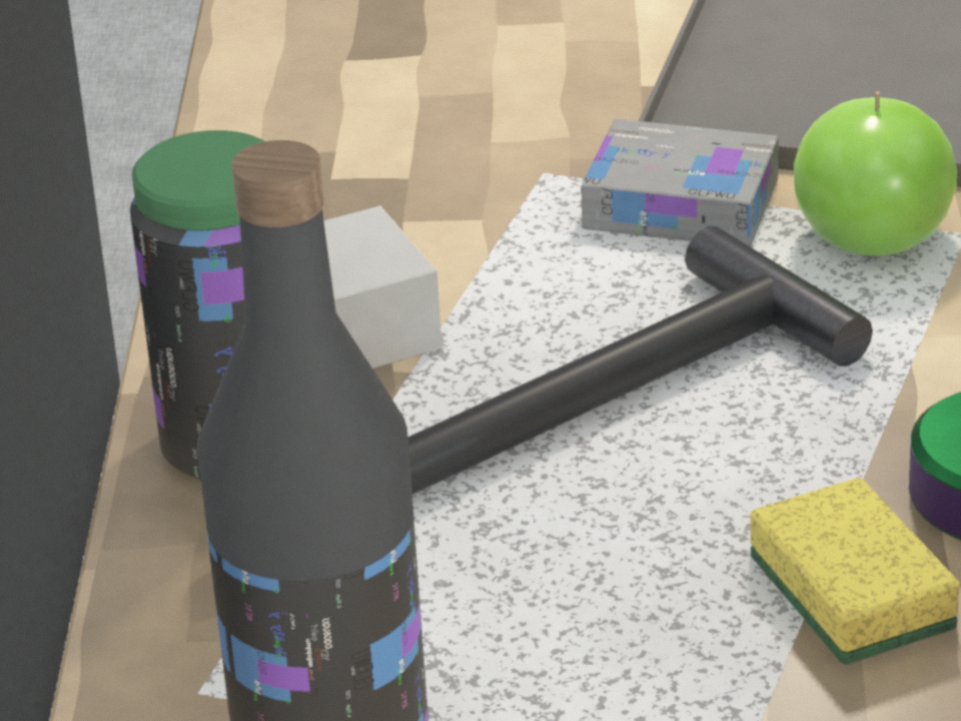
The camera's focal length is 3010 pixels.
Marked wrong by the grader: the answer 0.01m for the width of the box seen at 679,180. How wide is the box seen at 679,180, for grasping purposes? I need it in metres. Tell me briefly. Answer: 0.1m
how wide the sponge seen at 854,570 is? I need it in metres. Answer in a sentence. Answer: It's about 0.06m across.
